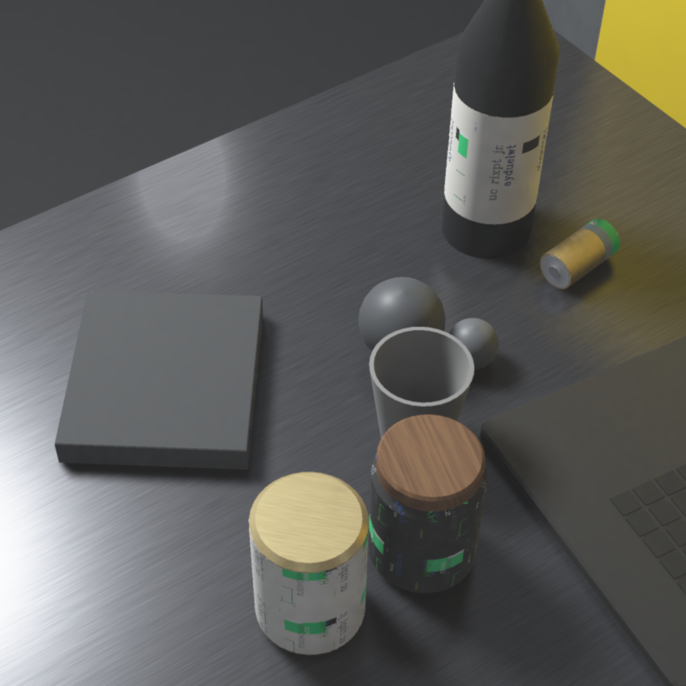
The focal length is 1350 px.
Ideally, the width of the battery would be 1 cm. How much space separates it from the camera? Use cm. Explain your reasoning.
Actual span ≈ 3.2 cm
Opposite edges: (568, 237), (591, 269)
Span in pixels = sqrt((591 - 568)^2 + (269 - 237)^2) = 39 px
Depth = focal length * actual span / span in pixels = 1350 * 3.2 / 39 = 110.8 cm
